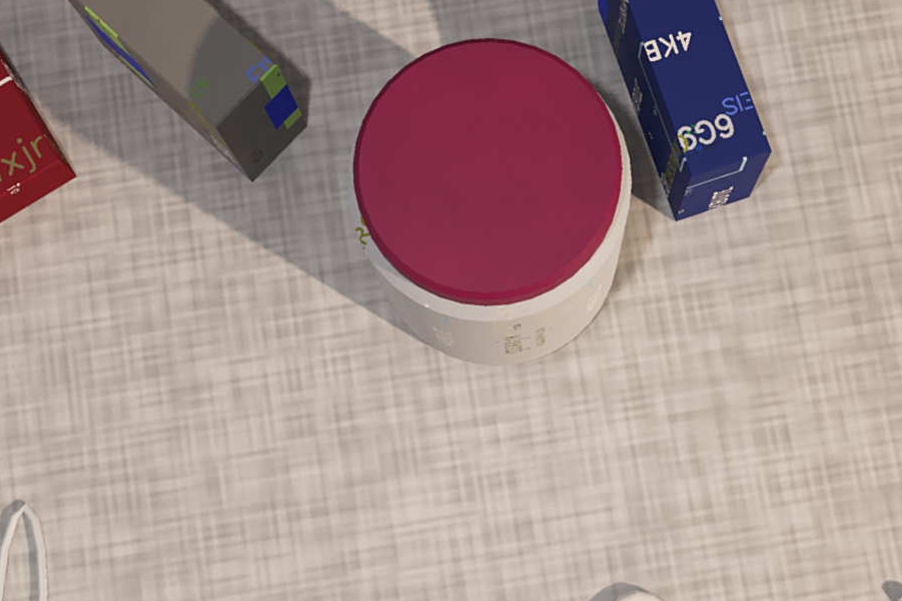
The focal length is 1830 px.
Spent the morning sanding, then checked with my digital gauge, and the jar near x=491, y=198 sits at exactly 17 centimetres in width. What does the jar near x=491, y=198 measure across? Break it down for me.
Physical span ≈ 17.0 cm (as stated)
There's nothing to calculate: the width is 17.0 cm.
